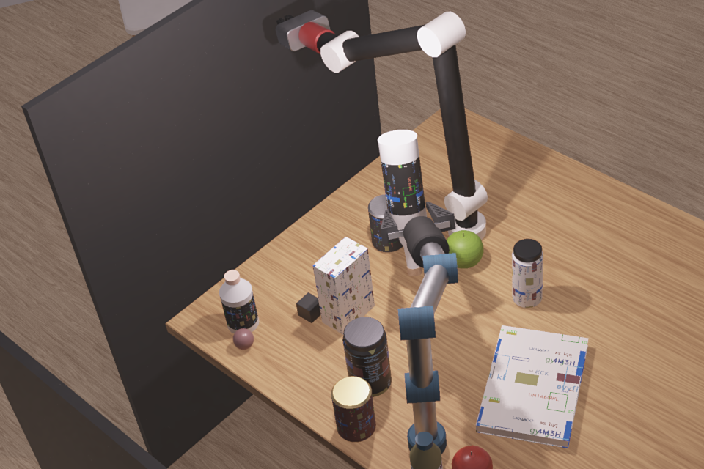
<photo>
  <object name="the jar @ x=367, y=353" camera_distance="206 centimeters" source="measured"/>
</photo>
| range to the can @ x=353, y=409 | 201 centimeters |
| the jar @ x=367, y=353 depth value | 206 centimeters |
